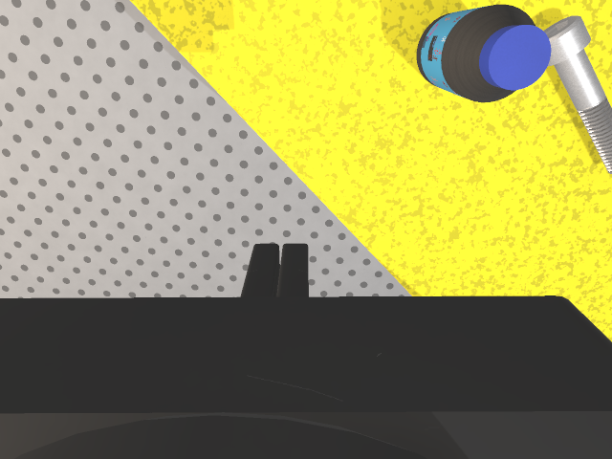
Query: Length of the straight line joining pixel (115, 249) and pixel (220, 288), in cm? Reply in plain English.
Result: Just about 32 centimetres.
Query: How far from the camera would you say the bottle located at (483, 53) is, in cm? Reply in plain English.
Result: Its depth is about 21 centimetres.
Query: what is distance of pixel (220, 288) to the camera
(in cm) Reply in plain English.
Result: About 122.7 centimetres from the camera.
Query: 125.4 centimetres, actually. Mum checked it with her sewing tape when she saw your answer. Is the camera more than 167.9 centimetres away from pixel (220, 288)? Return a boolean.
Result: false
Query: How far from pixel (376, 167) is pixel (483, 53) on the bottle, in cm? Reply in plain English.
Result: I get 14.6 centimetres.
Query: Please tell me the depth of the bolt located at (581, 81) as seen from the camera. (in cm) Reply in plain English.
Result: The depth is 29.5 centimetres.
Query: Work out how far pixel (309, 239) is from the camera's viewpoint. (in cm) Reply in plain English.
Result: 117.6 centimetres.
